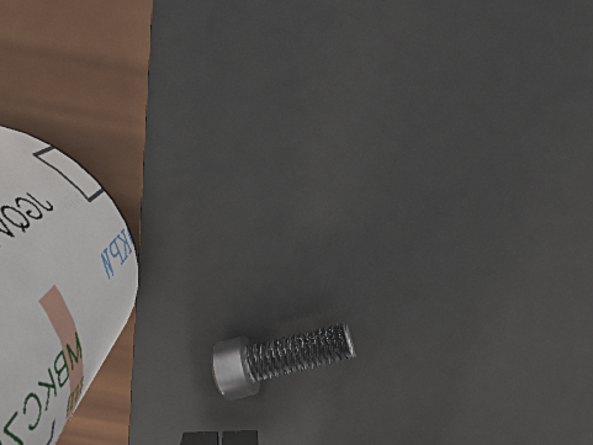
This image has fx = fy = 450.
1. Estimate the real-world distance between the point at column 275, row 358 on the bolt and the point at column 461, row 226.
45mm
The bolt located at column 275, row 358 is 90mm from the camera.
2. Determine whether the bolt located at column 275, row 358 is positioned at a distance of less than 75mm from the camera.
no
